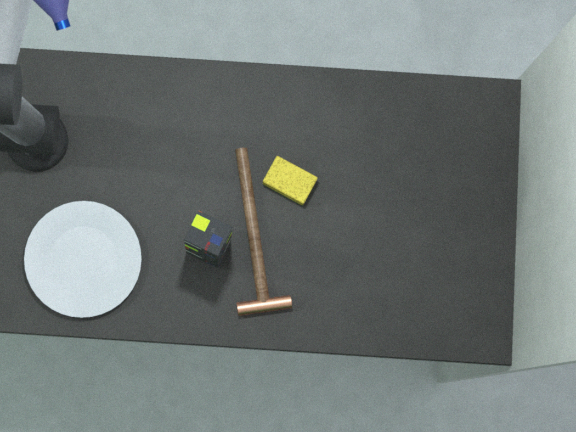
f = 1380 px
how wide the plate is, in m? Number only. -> 0.24
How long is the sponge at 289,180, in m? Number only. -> 0.1
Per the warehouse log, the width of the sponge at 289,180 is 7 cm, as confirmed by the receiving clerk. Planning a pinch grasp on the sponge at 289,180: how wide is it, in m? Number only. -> 0.07
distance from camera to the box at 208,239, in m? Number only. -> 2.8
